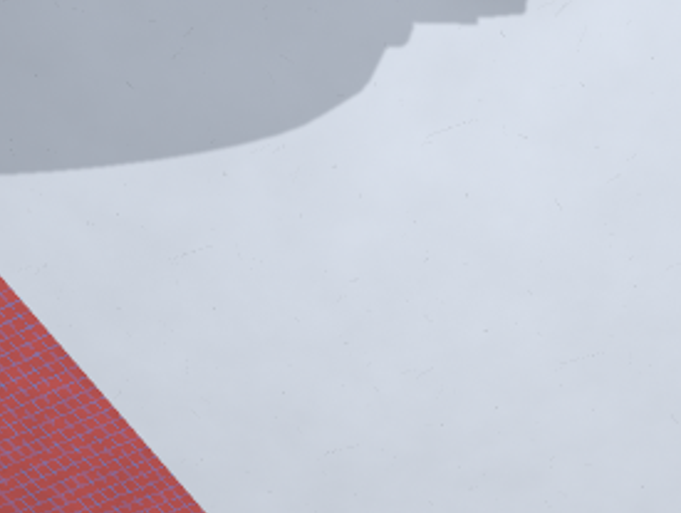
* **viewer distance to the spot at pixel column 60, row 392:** 181 cm.
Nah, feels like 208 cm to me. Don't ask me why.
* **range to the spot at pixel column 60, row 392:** 181 cm.
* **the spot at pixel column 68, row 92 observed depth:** 43 cm.
